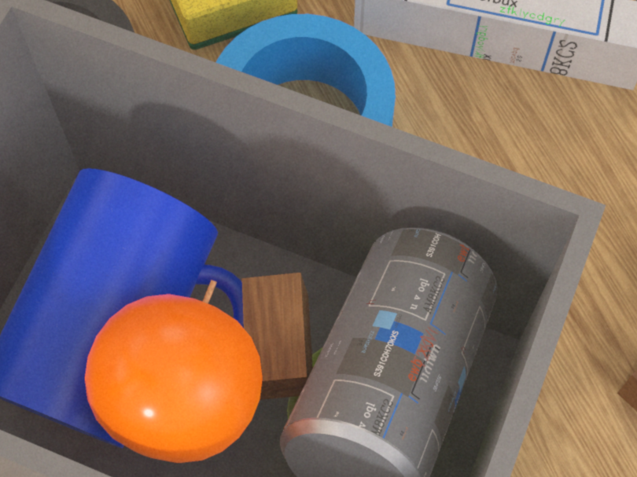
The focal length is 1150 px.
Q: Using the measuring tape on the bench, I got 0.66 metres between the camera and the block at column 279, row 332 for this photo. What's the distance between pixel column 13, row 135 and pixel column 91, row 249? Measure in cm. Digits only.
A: 13.9
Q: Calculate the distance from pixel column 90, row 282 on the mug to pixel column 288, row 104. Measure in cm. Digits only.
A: 15
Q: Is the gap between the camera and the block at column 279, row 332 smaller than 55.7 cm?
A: no
